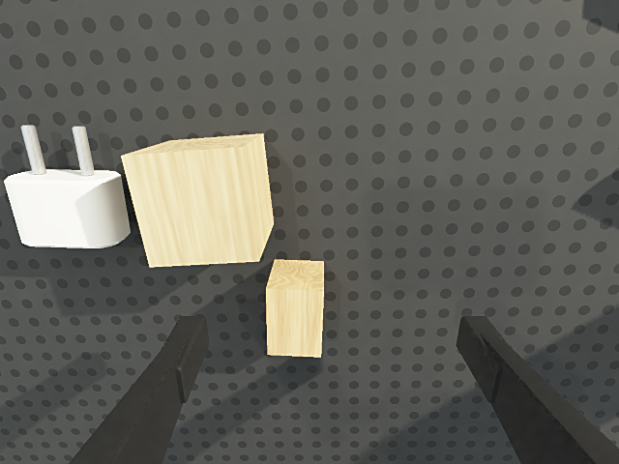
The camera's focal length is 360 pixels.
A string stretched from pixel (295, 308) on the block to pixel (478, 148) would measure 94 mm.
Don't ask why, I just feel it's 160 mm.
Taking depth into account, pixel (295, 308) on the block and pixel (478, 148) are 94 mm apart.
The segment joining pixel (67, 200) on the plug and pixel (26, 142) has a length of 27 mm.
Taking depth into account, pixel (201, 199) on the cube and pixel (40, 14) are 93 mm apart.
